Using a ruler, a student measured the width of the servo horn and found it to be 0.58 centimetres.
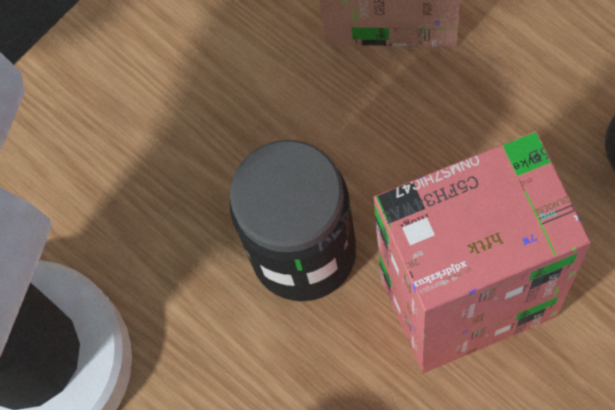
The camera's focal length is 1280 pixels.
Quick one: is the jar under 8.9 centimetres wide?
yep

